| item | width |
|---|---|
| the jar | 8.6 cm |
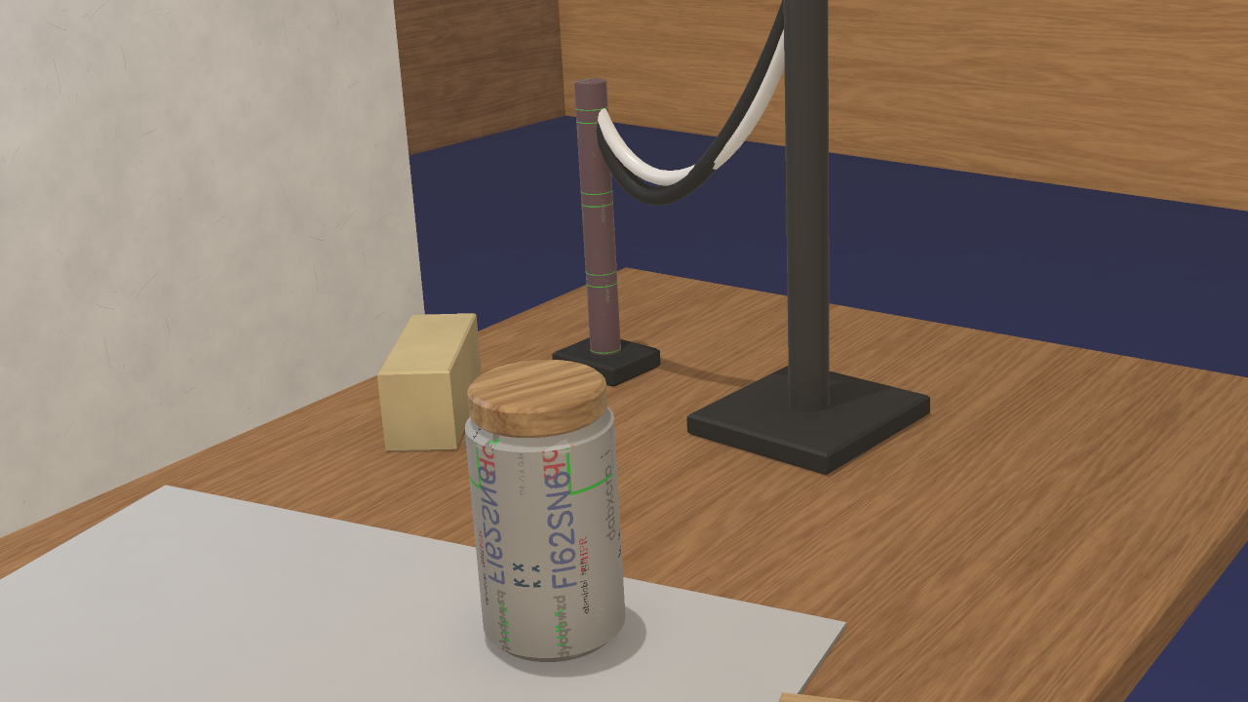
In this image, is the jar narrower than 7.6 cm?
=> no
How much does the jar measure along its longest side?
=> 18.1 cm.
